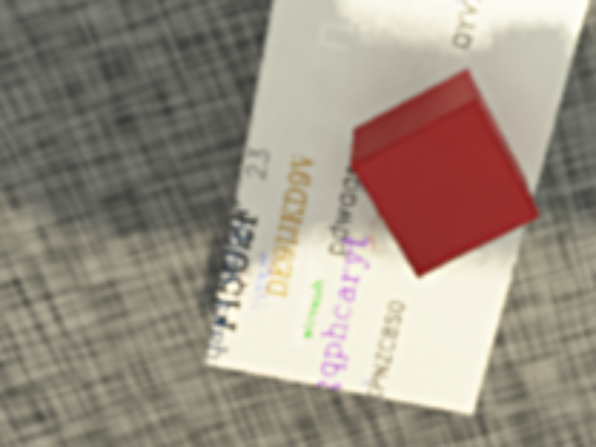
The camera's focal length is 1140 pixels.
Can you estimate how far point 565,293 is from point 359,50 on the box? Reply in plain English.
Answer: 0.098 metres or so.
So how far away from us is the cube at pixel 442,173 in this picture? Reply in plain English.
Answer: 0.228 metres.
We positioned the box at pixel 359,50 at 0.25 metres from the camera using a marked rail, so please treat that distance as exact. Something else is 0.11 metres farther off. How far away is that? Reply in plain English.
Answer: That comes to 0.36 metres.
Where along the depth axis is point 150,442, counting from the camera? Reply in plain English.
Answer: 0.329 metres.
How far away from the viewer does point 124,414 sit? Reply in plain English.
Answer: 0.326 metres from the camera.
